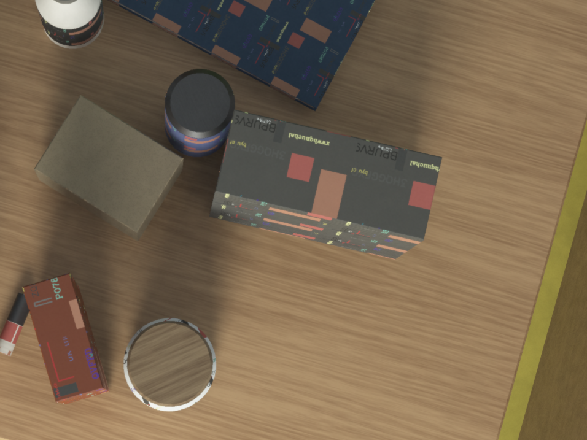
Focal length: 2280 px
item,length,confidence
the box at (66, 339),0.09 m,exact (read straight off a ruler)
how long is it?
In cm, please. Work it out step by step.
Actual span ≈ 9.0 cm, as given
There's nothing to calculate: the length is 9.0 cm.
